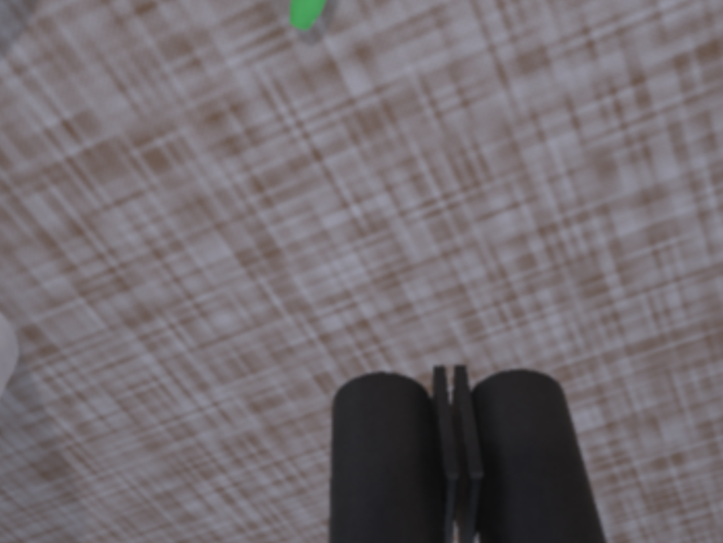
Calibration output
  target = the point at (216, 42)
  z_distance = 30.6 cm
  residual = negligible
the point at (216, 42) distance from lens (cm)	30.6
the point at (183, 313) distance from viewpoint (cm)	39.4
